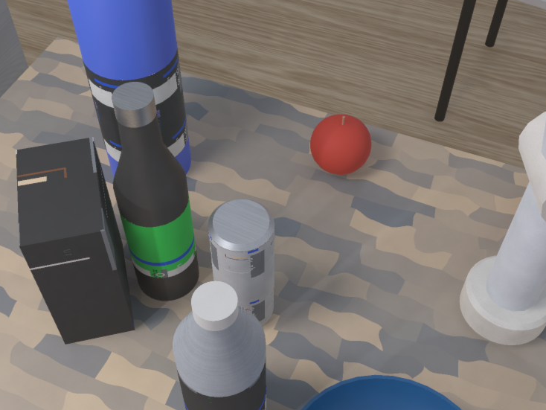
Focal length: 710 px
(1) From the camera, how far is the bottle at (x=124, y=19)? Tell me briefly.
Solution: It's roughly 589 mm from the lens.
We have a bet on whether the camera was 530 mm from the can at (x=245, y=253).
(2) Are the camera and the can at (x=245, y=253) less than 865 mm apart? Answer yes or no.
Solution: yes
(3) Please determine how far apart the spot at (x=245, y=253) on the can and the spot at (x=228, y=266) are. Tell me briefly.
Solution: 25 mm
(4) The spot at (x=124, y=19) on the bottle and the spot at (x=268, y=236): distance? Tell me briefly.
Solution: Approximately 215 mm.
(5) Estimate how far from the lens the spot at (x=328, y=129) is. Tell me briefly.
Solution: 738 mm, roughly.
